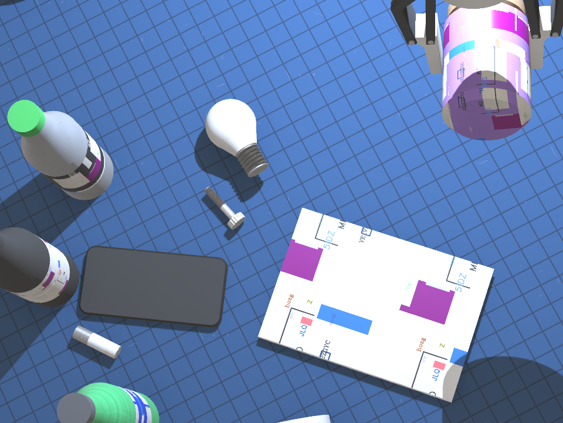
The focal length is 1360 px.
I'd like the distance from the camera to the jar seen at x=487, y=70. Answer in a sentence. The depth of the jar seen at x=487, y=70 is 41.7 in.
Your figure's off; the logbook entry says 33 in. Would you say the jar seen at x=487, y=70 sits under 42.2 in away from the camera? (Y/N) Y
